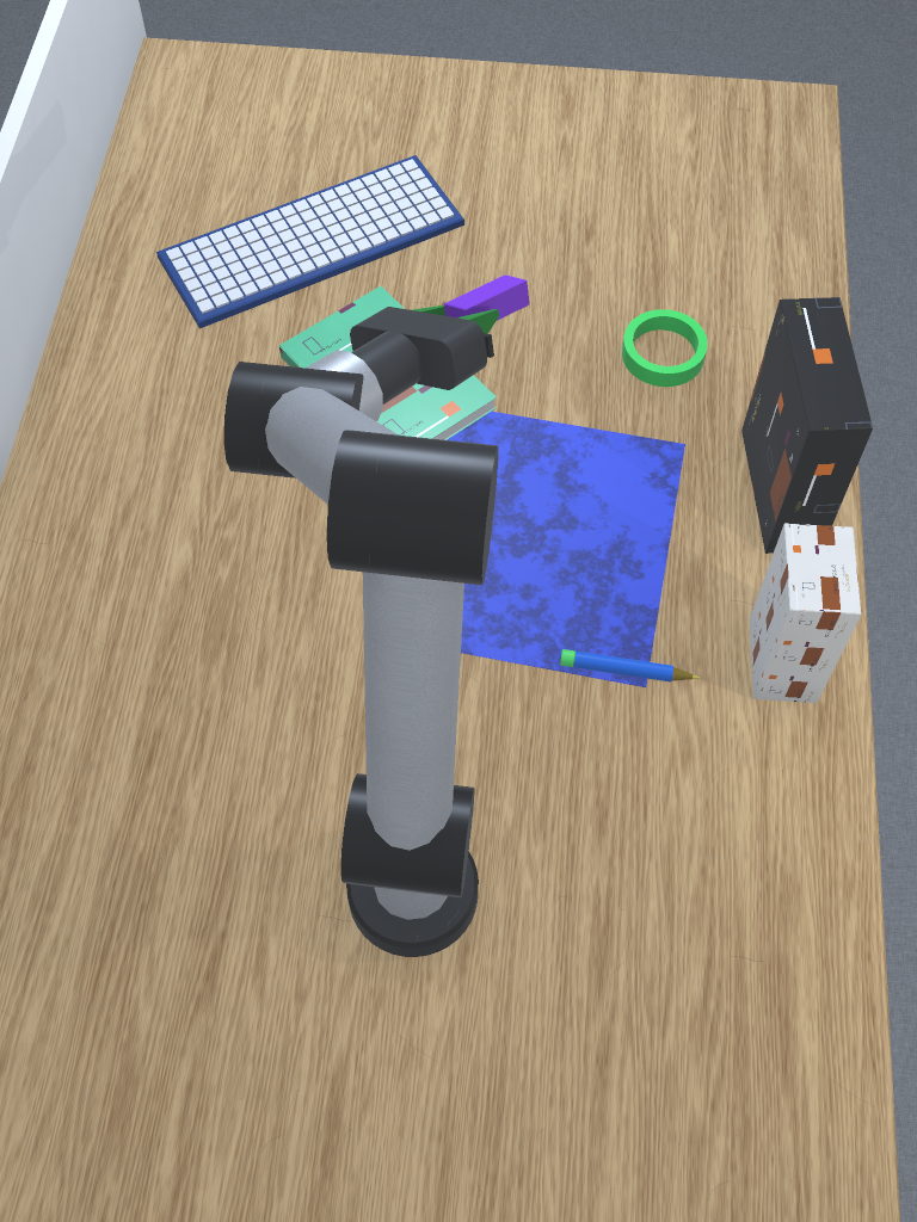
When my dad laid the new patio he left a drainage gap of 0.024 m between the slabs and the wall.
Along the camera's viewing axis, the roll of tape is 1.67 m out.
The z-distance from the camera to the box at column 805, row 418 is 1.34 m.
